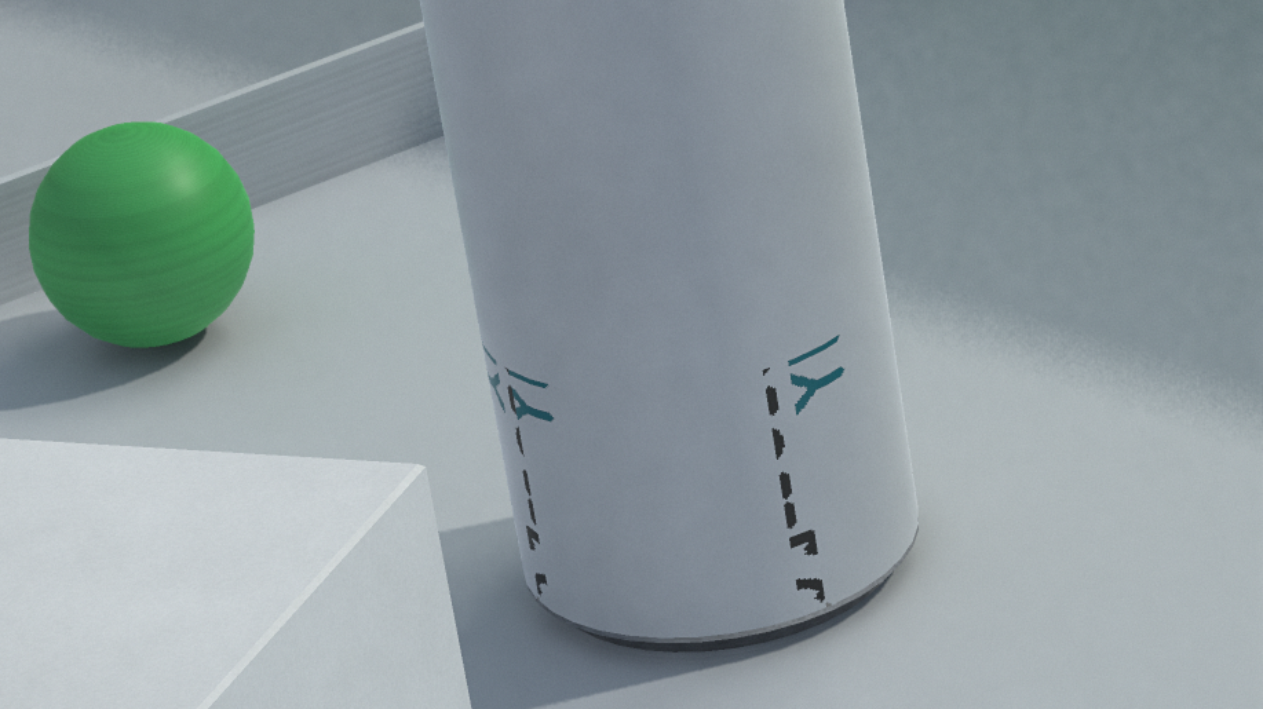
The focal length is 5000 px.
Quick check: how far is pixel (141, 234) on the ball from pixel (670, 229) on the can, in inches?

7 inches

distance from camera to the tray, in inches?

43.5 inches

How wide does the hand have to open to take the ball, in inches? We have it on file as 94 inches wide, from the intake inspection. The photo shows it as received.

I think there's been a mix-up: it looks like 1.6 inches, not 94 inches.

